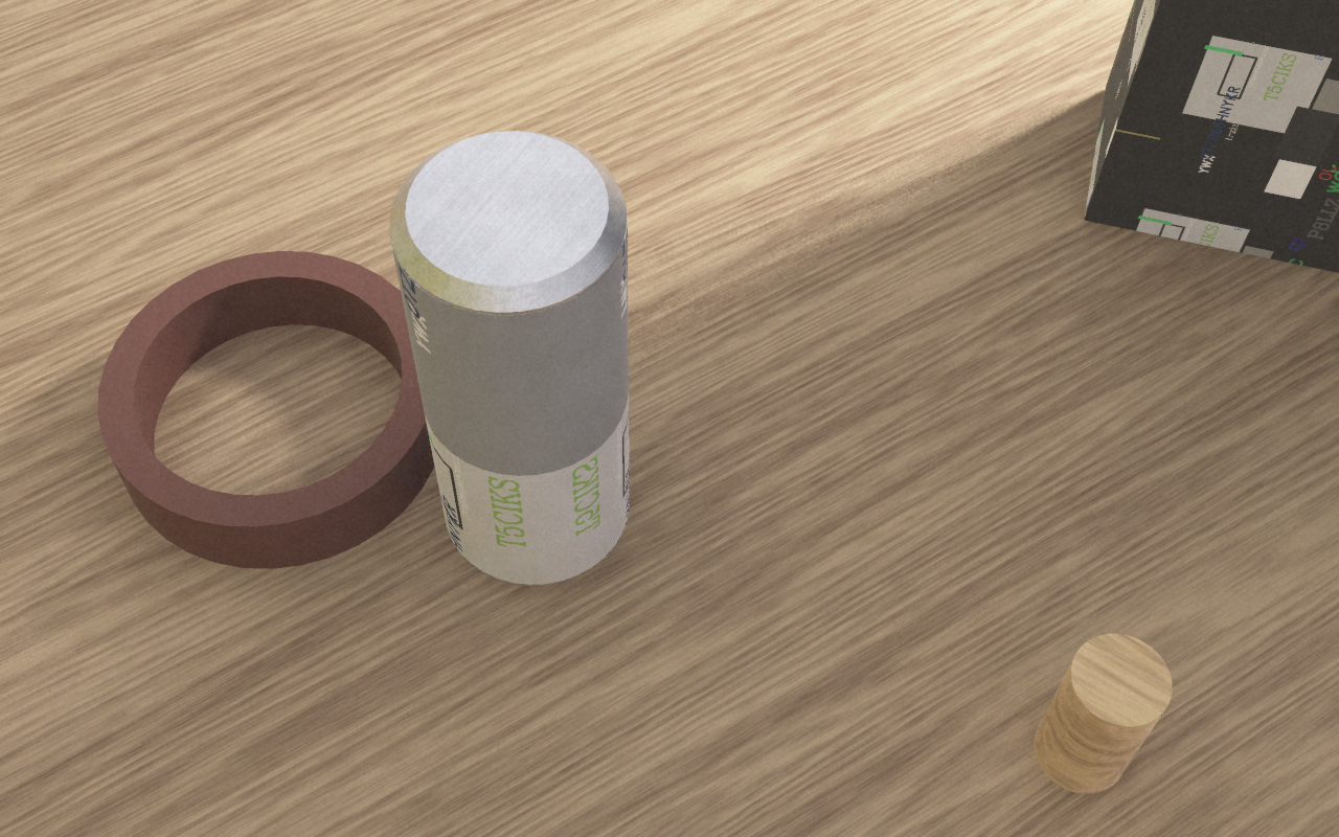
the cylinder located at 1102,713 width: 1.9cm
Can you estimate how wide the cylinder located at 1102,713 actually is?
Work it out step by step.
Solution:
Real size = 1.9 cm (your figure)
There's nothing to calculate: the width is 1.9 cm.
